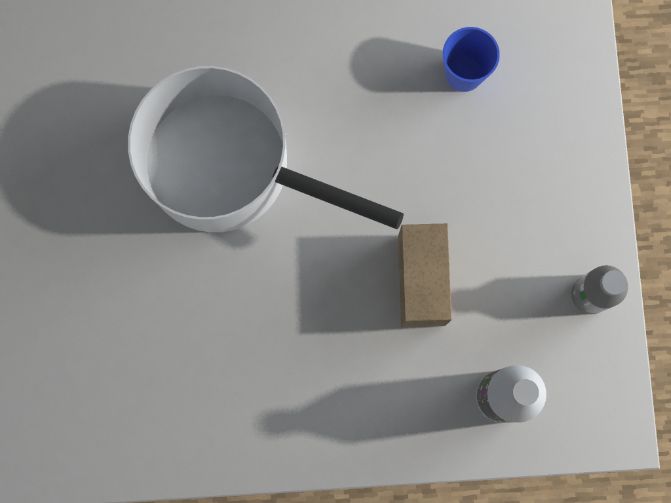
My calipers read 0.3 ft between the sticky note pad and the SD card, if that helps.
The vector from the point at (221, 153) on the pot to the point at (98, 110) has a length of 0.6 ft.
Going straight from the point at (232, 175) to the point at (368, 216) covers 0.8 ft.
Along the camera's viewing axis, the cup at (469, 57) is 5.2 ft out.
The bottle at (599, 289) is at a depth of 4.7 ft.
